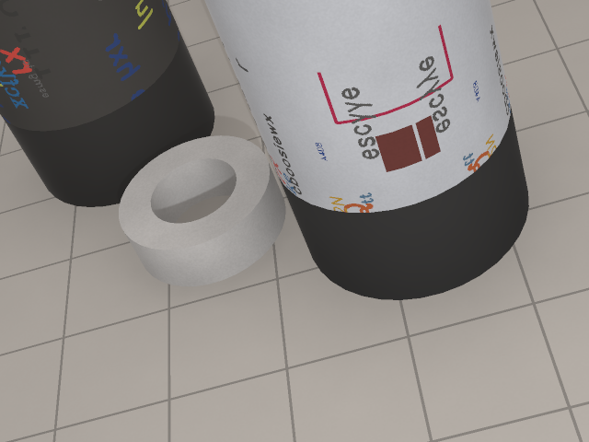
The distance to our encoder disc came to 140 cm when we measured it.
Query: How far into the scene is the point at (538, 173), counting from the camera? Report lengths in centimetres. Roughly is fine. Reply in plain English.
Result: It's 36 cm away.
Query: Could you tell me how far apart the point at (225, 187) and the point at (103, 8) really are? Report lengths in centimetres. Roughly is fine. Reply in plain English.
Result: roughly 8 cm
